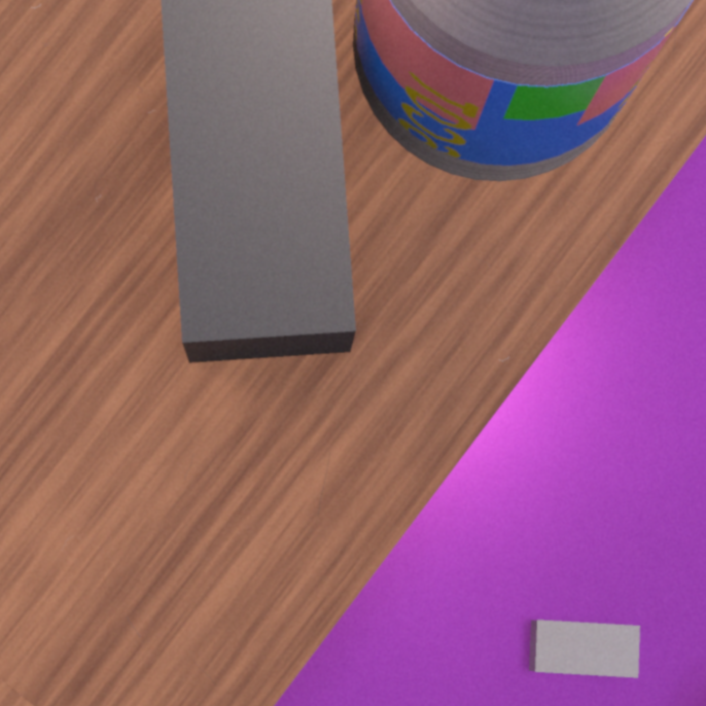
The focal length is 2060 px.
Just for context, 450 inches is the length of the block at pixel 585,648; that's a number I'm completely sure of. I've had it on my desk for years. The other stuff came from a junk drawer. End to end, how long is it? About 1.9 inches, going by the photo. Is 450 inches a typo?
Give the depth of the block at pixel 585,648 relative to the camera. around 35.8 inches
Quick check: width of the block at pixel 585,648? around 0.9 inches
